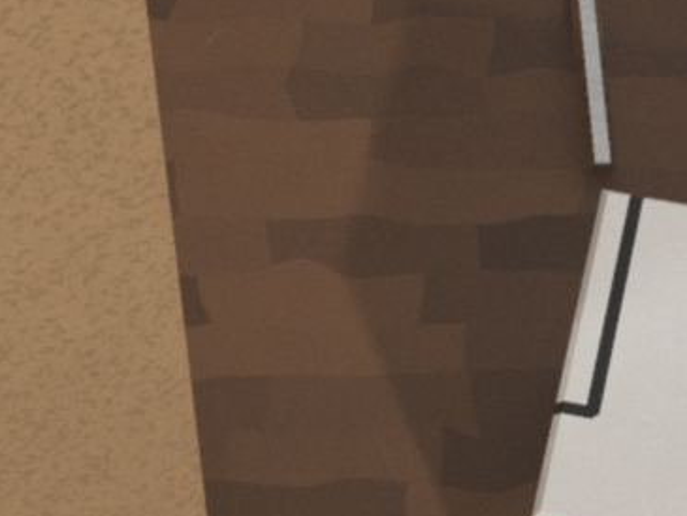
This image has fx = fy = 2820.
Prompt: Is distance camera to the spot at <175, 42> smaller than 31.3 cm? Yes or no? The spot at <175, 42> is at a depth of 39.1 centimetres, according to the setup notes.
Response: No

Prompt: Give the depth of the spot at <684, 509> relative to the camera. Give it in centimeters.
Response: The depth is 30.4 cm.

